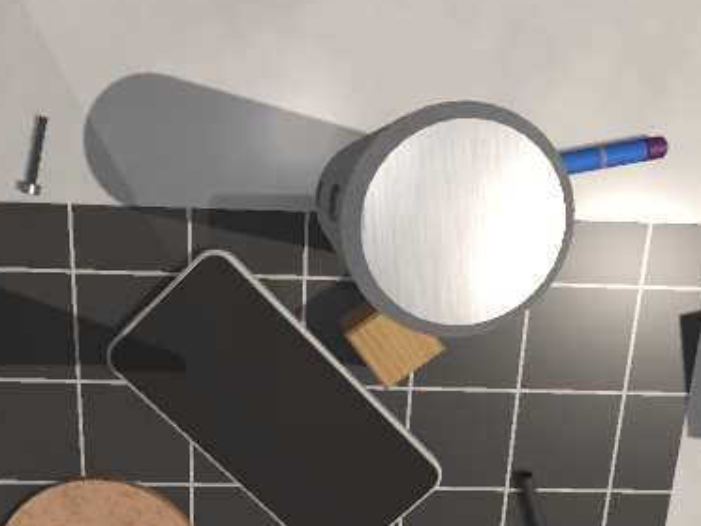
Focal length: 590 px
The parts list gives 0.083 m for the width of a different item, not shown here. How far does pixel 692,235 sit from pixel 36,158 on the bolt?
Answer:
approximately 0.29 m
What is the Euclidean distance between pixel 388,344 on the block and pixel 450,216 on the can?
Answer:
approximately 0.12 m
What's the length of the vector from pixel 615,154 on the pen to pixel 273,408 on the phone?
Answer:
approximately 0.184 m
